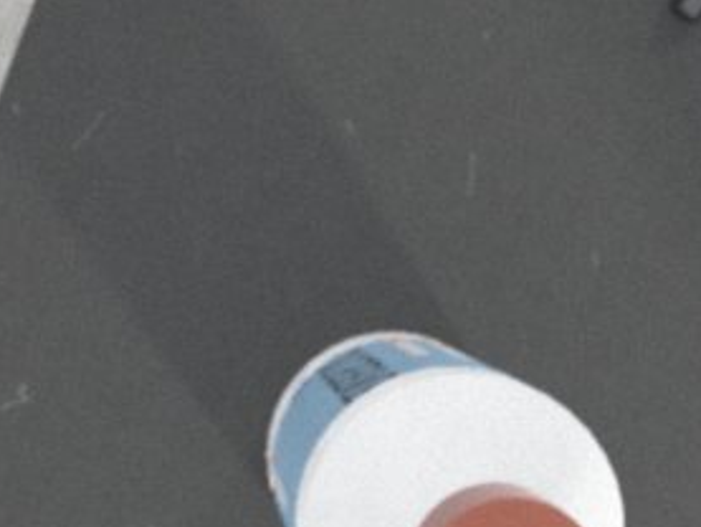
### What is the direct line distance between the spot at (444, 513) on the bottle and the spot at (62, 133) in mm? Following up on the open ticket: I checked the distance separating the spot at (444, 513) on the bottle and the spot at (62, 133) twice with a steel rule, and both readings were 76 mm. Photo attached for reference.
76 mm

